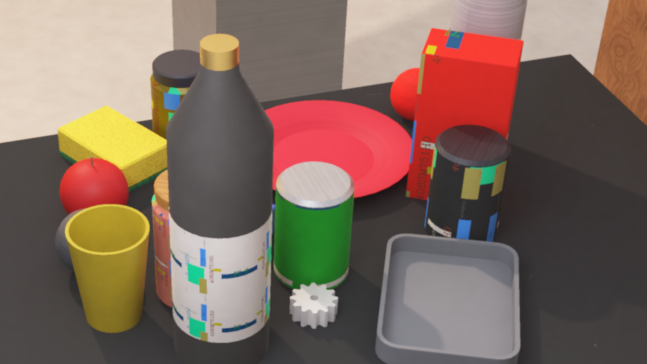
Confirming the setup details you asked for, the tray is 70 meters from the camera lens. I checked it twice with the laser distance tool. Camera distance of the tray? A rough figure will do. I think there's been a mix-up: it looks like 1.17 meters, not 70 meters.
